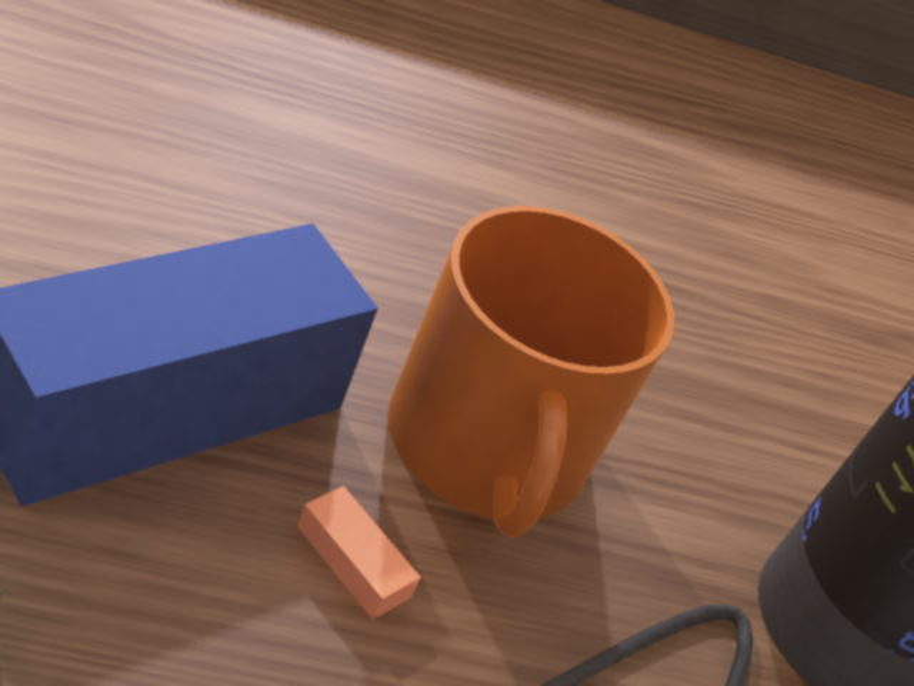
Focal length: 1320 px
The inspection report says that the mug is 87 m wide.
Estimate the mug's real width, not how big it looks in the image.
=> It looks closer to 87 mm, so I'd double-check that 87 m.
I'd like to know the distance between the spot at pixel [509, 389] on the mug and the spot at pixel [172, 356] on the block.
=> 122 mm
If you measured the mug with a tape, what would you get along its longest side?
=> 127 mm
